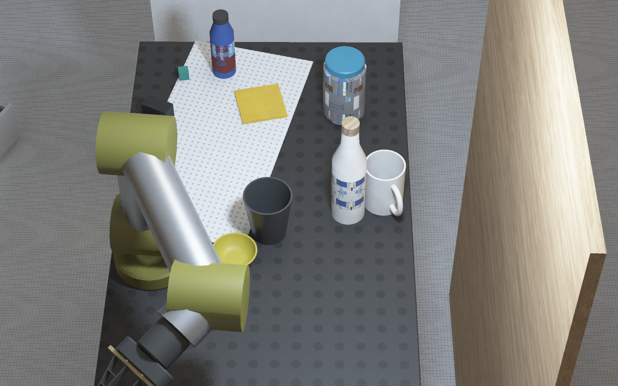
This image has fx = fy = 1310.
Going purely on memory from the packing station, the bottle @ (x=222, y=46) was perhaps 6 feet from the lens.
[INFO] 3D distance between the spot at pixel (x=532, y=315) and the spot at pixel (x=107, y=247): 5 feet
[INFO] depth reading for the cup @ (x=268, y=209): 8 feet
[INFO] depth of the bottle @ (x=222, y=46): 8 feet
